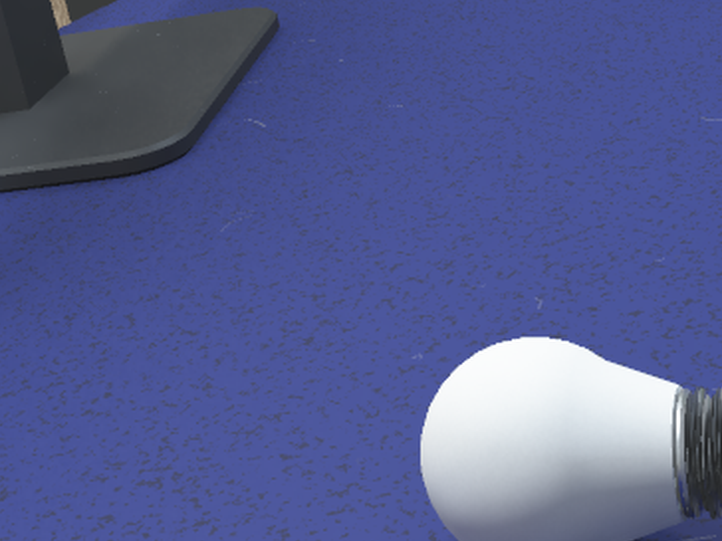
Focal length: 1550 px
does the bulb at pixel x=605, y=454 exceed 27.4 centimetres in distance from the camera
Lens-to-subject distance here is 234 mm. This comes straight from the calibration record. No
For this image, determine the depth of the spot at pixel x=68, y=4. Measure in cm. 218.1
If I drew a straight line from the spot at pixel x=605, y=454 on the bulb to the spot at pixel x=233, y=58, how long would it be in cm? 35.6
